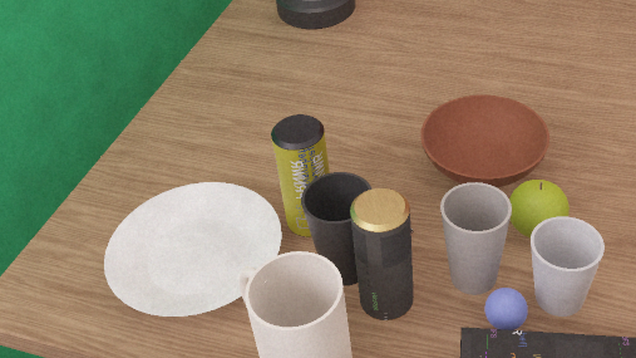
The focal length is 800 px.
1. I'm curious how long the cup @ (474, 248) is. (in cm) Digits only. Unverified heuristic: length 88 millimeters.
10.9
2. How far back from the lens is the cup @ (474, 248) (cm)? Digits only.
73.7
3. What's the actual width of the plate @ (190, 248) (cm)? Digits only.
18.1
